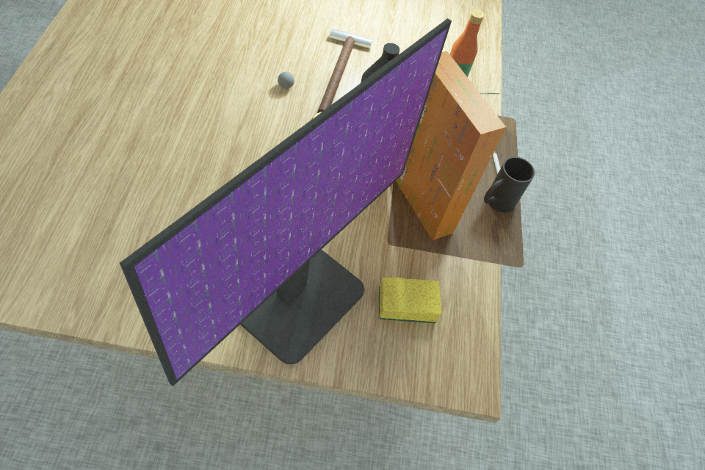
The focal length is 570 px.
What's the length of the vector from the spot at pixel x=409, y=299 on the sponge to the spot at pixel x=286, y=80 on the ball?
Somewhere around 62.1 cm.

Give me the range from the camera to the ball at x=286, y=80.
Around 135.3 cm.

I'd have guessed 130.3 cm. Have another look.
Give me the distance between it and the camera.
The ball at x=286, y=80 sits about 135.3 cm away.

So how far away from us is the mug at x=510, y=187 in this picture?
It's about 119.4 cm away.

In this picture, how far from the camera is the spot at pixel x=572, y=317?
The spot at pixel x=572, y=317 sits about 183.8 cm away.

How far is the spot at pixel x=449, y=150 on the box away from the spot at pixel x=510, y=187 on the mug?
It's about 23.1 cm.

